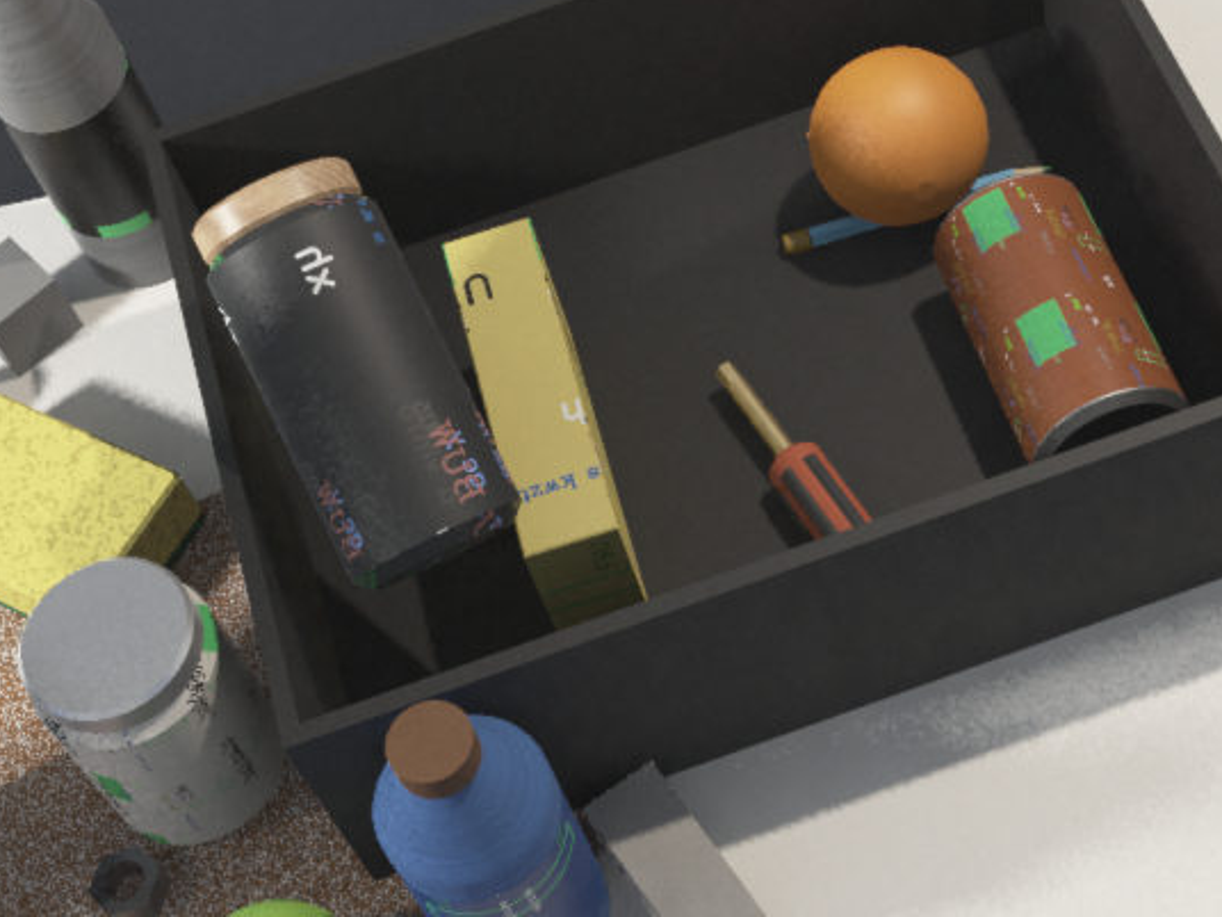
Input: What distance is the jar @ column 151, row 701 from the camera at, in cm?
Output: That's 92.3 centimetres.
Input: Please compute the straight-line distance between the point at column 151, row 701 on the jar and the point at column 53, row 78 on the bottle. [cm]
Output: Close to 28.6 centimetres.
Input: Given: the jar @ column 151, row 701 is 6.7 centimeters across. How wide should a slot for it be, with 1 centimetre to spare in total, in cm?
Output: That would be 7.7 centimetres.
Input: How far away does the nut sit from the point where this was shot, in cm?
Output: 97.4 centimetres from the camera.
